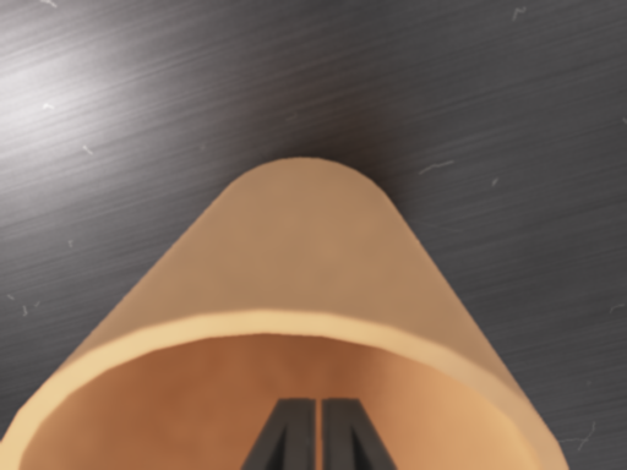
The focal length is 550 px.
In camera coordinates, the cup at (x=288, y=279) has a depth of 2.8 inches.
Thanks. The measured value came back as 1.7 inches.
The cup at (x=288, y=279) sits 1.7 inches from the camera.
